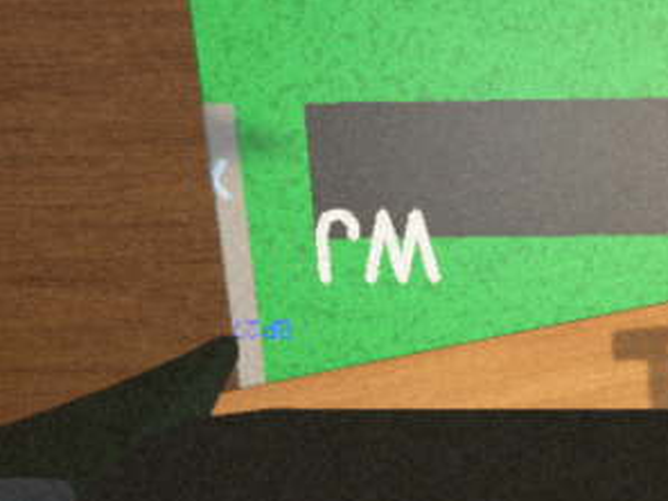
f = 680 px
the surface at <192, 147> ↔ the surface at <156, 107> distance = 6.9 centimetres
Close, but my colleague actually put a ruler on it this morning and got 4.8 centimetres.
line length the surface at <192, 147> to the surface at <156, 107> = 4.8 centimetres
